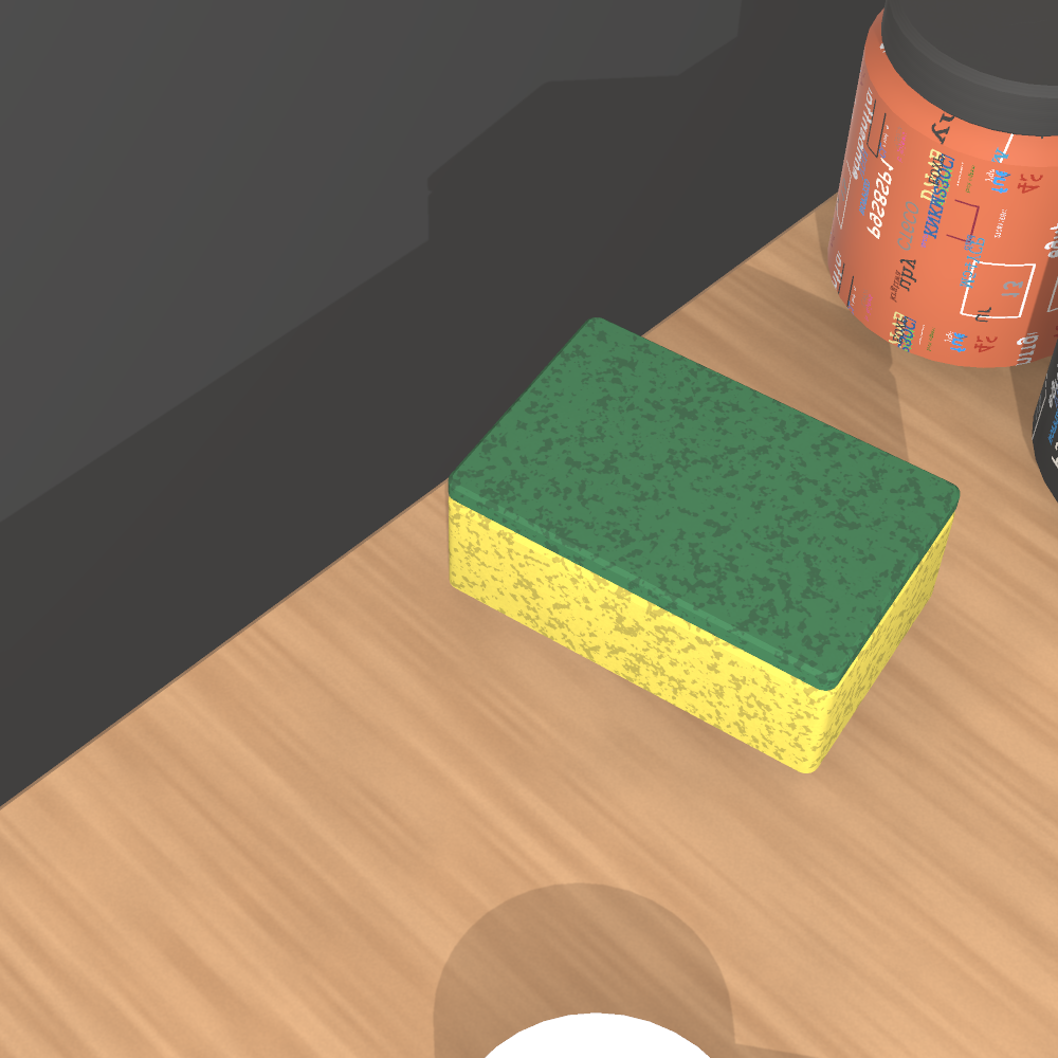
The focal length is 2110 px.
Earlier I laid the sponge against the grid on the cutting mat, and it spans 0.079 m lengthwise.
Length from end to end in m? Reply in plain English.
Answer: 0.079 m, as you mentioned.
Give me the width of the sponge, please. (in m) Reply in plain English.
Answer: 0.055 m
